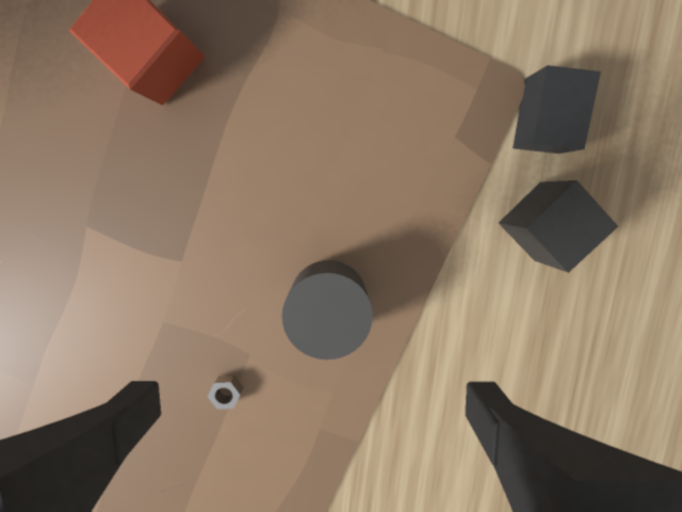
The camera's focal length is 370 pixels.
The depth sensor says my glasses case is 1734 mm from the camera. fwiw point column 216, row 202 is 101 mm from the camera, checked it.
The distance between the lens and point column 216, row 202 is 101 mm.
